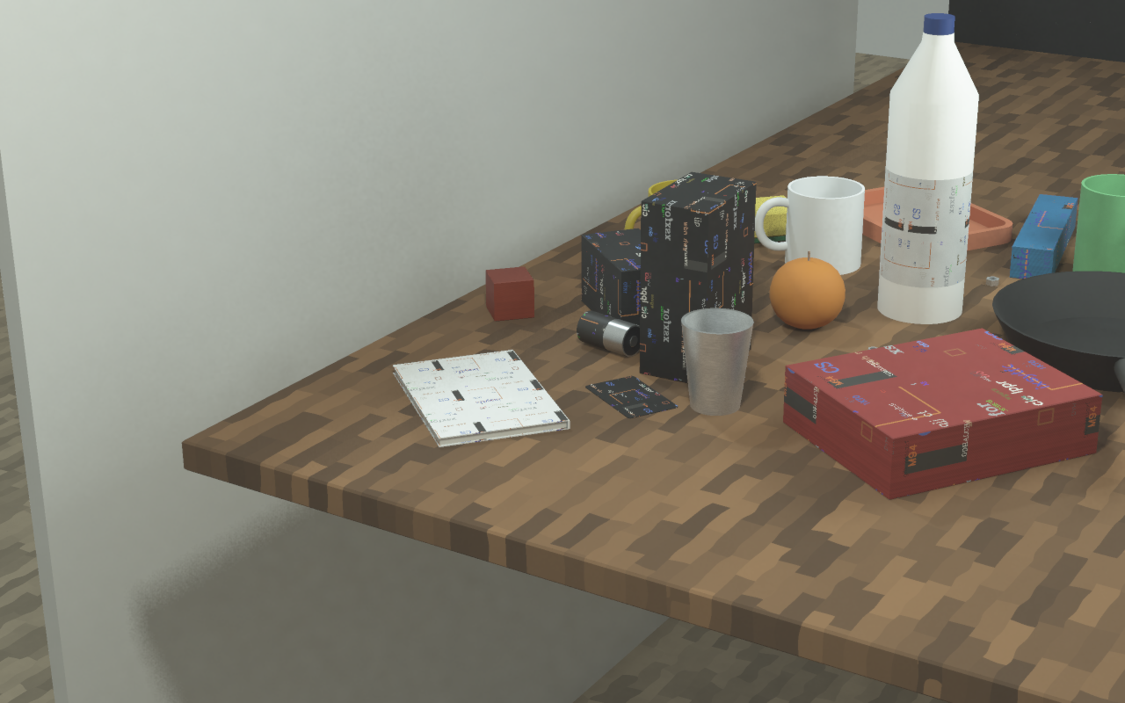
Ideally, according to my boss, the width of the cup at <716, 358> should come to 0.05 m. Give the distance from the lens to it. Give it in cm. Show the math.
Actual size ≈ 5.5 cm
Edges: (685, 362), (746, 362)
Apparent size = 746 − 685 = 61 px
Focal length ≈ 1890 px
Distance from the camera = focal length × actual size / apparent size = 1890 × 5.5 / 61 = 170.4 cm
